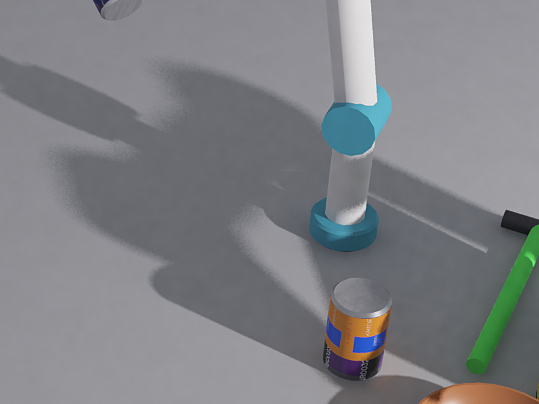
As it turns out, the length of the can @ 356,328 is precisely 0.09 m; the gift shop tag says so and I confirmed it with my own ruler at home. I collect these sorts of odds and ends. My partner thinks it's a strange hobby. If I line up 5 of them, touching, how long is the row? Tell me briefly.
It works out to 0.45 m.
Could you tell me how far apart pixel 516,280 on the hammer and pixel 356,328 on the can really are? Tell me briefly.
0.22 m
